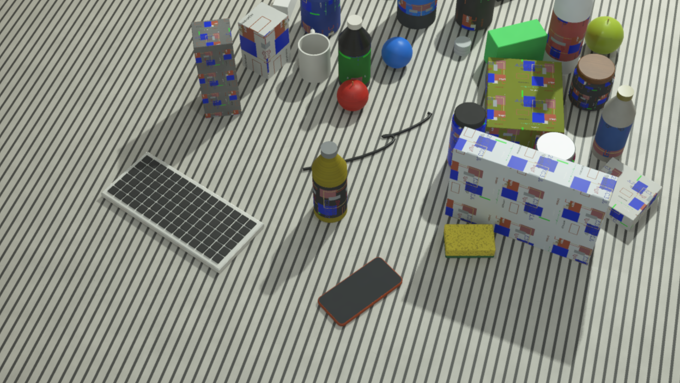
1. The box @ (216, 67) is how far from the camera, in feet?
6.4 ft
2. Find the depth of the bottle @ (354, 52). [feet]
6.6 ft
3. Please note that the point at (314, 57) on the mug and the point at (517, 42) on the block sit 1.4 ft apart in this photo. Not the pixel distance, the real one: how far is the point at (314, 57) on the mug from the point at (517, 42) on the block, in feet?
1.4 ft
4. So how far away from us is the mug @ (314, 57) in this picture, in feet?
6.8 ft
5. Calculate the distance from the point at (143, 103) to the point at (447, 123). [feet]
2.1 ft
